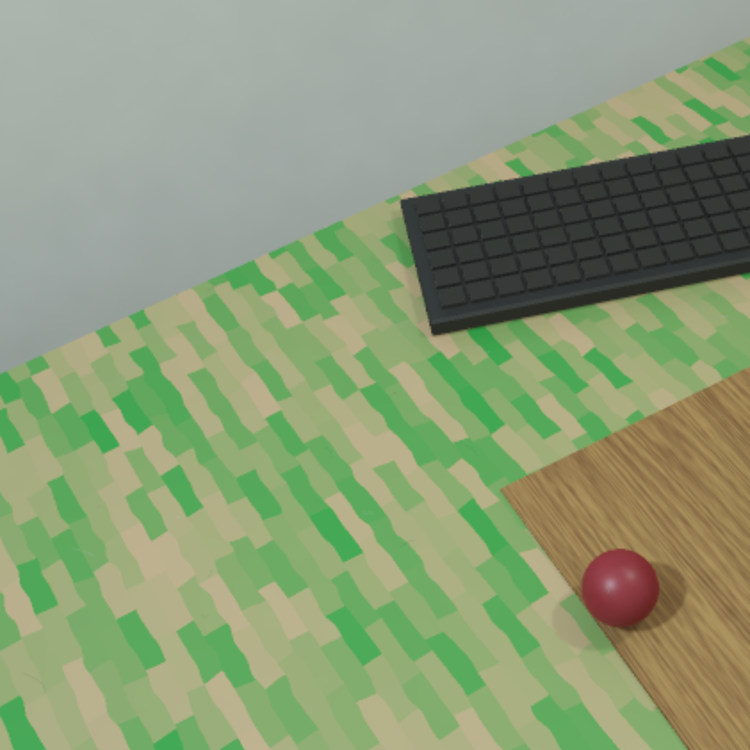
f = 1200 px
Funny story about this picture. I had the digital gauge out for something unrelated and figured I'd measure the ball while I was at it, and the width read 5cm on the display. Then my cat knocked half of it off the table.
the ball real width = 5cm
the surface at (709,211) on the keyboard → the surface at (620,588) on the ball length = 42cm
